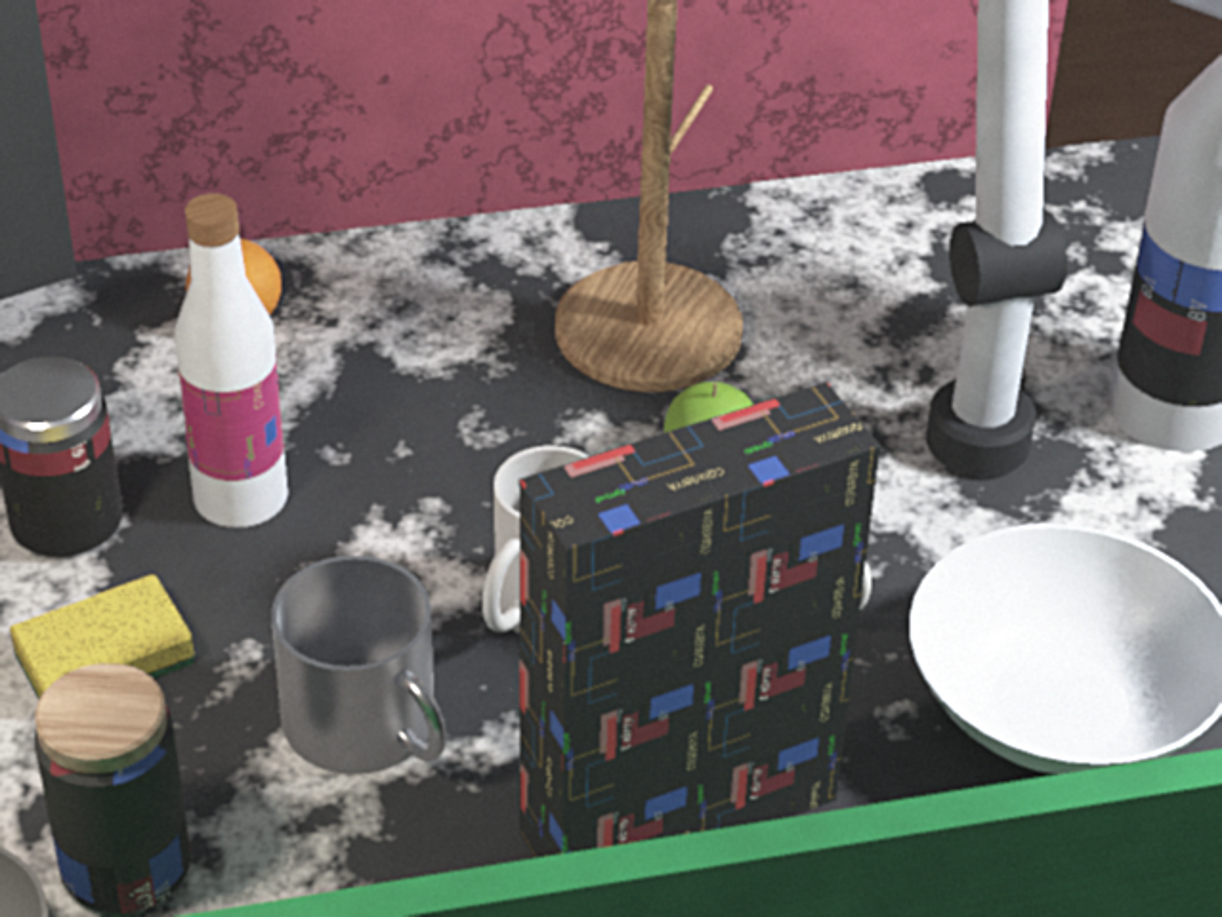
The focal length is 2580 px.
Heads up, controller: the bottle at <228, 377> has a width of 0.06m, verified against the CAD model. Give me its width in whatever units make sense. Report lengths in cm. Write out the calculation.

Real size ≈ 6.0 cm (given)
So the width is 6.0 cm.
